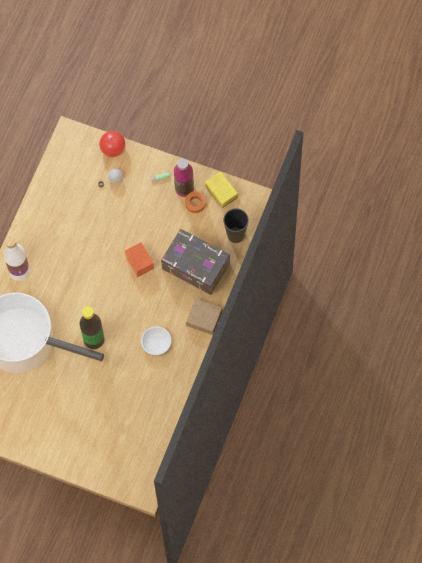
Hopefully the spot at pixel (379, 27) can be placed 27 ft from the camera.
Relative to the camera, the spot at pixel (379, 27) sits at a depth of 20.6 ft.
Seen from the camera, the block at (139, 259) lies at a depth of 17.3 ft.
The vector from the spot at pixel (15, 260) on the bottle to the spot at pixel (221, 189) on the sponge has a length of 2.1 ft.
